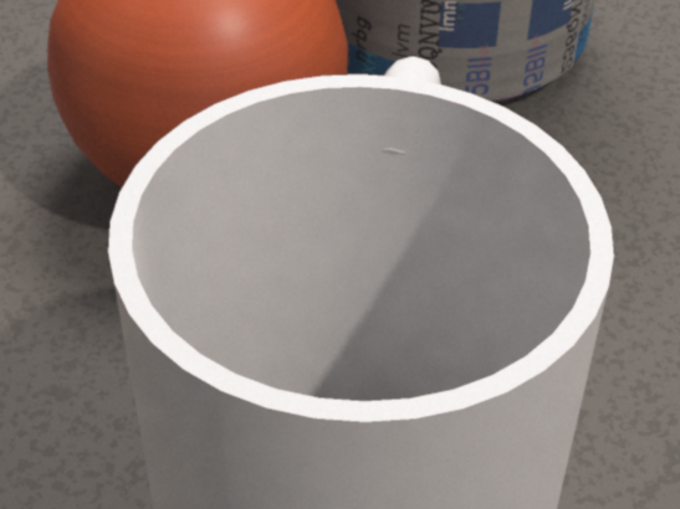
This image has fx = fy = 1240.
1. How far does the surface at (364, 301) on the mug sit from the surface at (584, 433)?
Just about 2.3 inches.
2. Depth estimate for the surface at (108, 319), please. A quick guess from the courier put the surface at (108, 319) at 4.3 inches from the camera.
Close to 10.7 inches.
